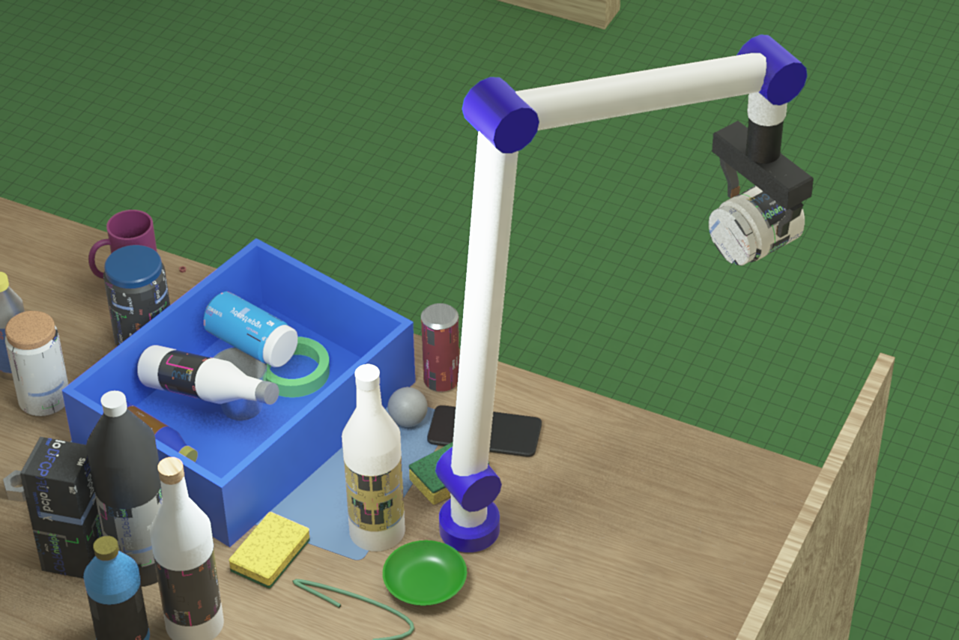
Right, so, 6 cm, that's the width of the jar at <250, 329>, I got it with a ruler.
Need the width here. 6 cm.
